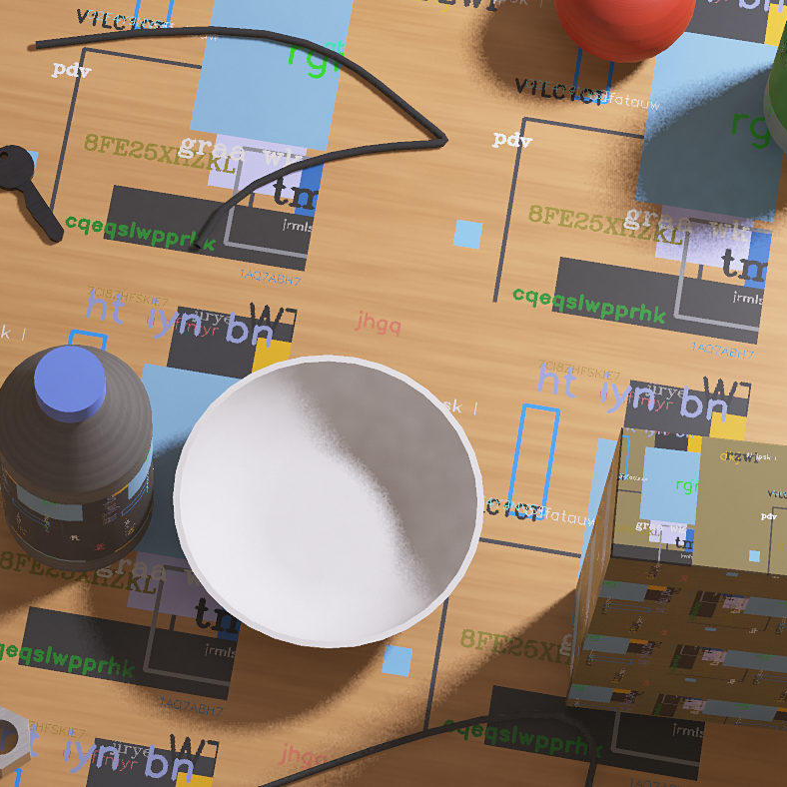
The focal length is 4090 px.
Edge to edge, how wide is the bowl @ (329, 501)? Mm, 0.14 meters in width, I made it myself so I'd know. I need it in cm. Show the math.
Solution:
Actual size ≈ 14.0 cm (as stated)
So the width is 14.0 cm.
